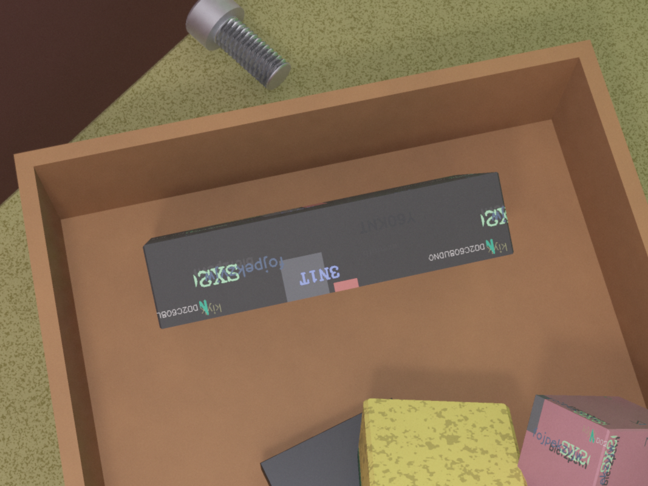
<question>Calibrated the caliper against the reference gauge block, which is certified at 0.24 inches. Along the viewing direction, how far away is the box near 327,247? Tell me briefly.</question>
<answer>21.9 inches or so.</answer>
